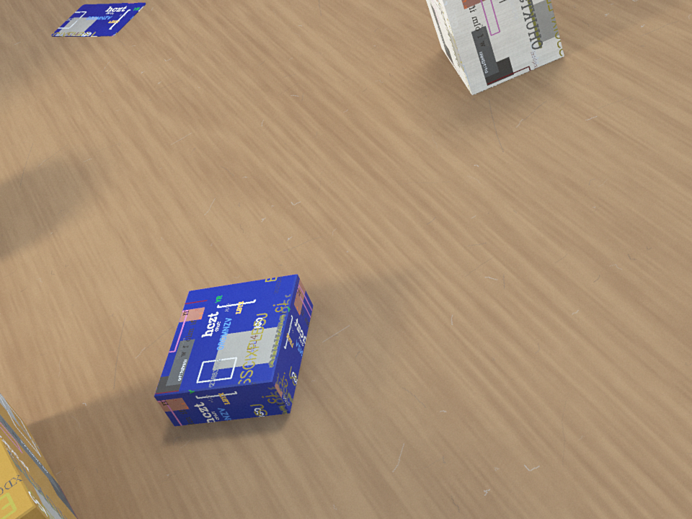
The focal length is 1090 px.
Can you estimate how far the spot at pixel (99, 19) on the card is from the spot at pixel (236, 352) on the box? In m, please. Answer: 0.555 metres
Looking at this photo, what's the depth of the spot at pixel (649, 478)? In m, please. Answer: 0.478 metres
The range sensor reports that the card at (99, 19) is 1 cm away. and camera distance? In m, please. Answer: About 1.034 metres, going by the photo. Is 1 cm a typo?
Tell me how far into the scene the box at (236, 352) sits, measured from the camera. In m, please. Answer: 0.585 metres
